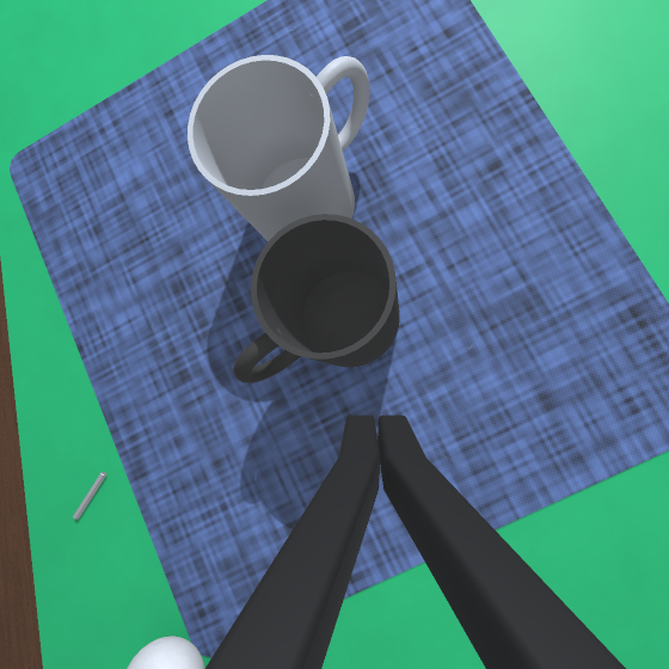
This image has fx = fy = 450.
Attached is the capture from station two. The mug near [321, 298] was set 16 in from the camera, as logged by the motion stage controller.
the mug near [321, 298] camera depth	16 in.
